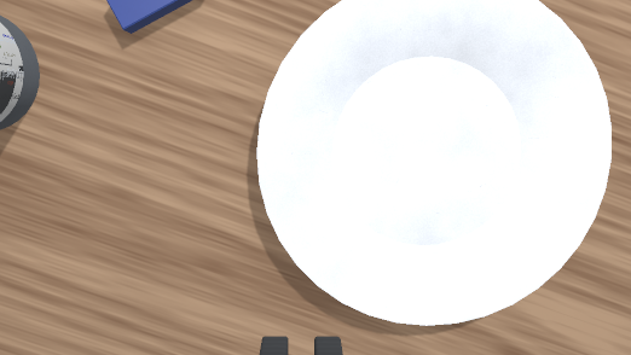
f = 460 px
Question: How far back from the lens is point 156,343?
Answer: Approximately 26.5 cm.

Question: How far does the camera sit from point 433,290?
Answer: Approximately 25.3 cm.

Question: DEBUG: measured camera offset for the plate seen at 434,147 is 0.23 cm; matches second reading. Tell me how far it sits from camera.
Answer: 0.23 cm can't be right. It looks like about 25.1 cm.

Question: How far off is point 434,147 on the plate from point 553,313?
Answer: Approximately 12.3 cm.

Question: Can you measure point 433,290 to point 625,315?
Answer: Approximately 12.1 cm.

